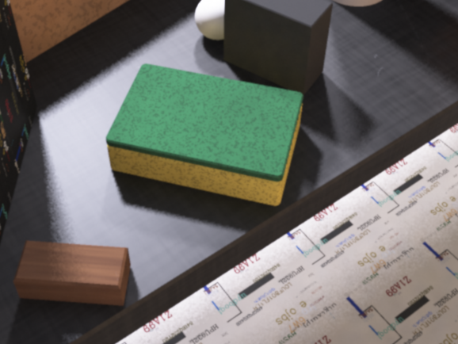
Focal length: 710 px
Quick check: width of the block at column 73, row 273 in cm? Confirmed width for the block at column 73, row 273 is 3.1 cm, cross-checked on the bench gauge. 3.1 cm
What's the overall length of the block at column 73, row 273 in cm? approximately 6.1 cm
